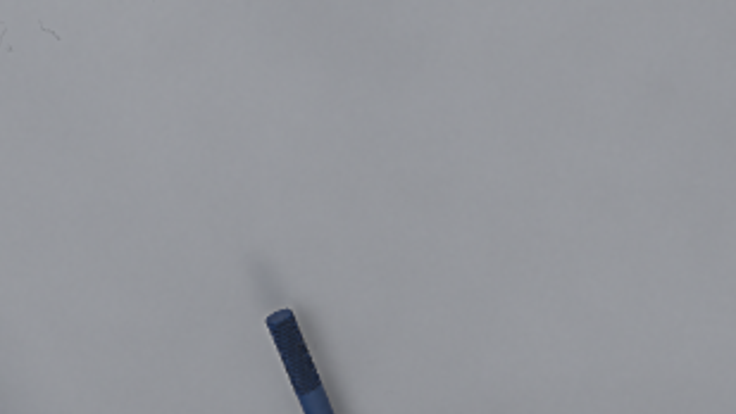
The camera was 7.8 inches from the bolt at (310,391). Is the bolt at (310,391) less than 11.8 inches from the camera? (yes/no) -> Yes.
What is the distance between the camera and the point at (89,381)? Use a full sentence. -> The point at (89,381) has a depth from the camera of 8.3 inches.
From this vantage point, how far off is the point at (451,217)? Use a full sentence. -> The range from the camera to the point at (451,217) is 7.6 inches.
